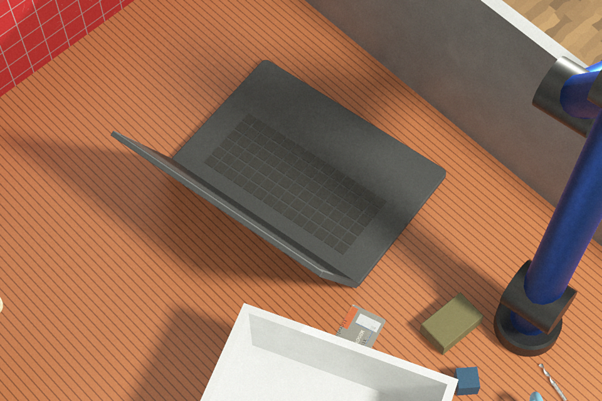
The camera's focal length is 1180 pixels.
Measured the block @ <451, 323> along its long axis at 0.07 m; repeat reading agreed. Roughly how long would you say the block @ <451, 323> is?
0.07 m.
